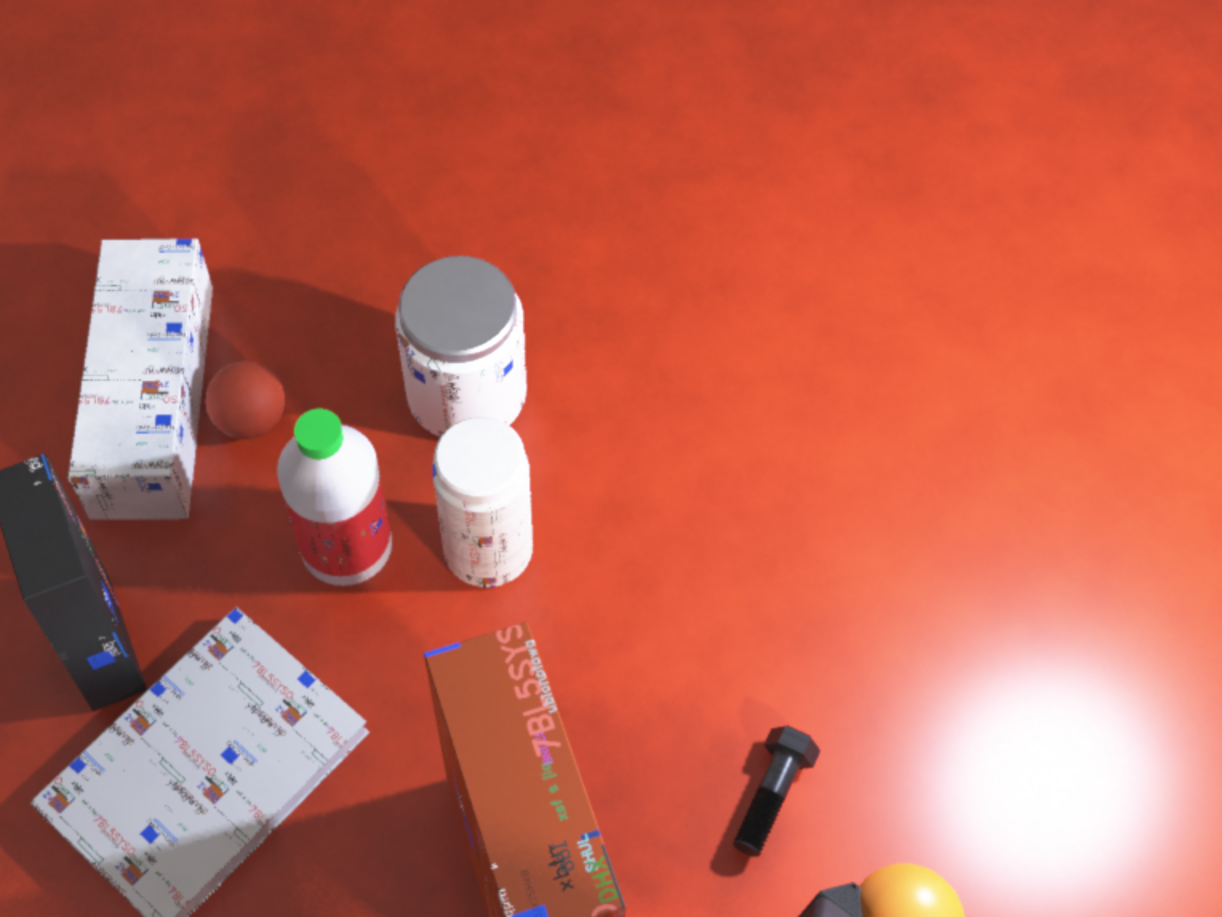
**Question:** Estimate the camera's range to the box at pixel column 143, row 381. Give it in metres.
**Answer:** 1.331

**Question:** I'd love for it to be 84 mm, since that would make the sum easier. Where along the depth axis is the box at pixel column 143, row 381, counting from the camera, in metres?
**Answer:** 1.331

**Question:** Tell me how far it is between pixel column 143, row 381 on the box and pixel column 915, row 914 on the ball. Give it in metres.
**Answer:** 0.644

